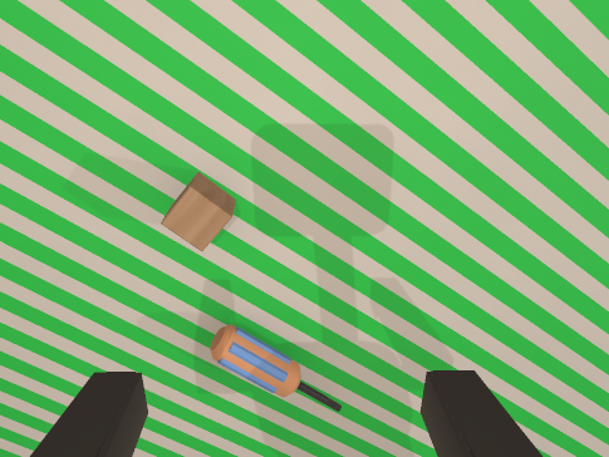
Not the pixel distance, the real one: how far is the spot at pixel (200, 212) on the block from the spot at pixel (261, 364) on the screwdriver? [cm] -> Between the spot at pixel (200, 212) on the block and the spot at pixel (261, 364) on the screwdriver, the distance is 8.5cm.
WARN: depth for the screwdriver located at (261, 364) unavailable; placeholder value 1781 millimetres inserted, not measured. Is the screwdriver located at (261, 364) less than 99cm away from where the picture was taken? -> yes
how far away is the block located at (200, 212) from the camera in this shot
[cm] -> Relative to the camera, the block located at (200, 212) sits at a depth of 15.4cm.
